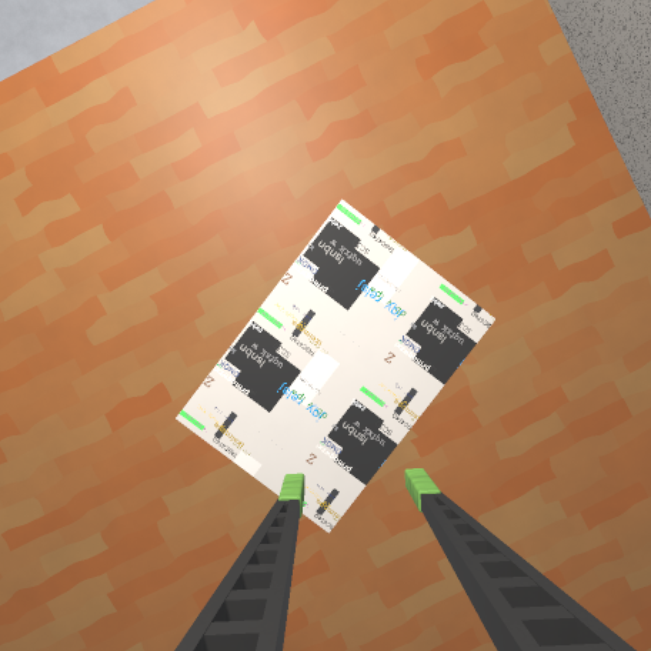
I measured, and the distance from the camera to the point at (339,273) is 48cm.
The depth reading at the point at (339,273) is 48cm.
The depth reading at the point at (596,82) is 63.9cm.
